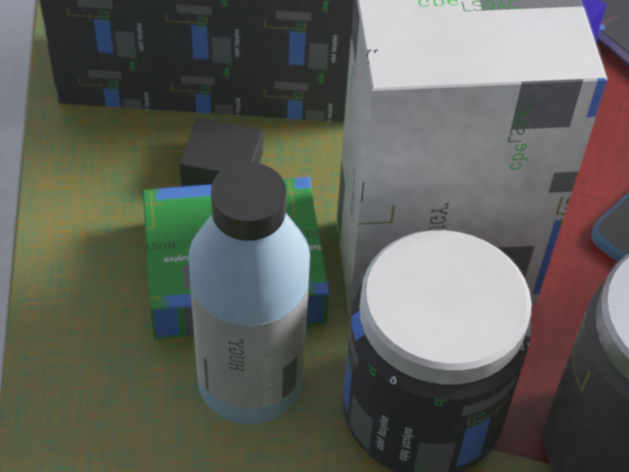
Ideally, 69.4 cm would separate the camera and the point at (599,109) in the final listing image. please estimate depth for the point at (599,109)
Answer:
72.2 cm
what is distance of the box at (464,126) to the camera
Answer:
52.3 cm
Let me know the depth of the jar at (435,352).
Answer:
50.3 cm
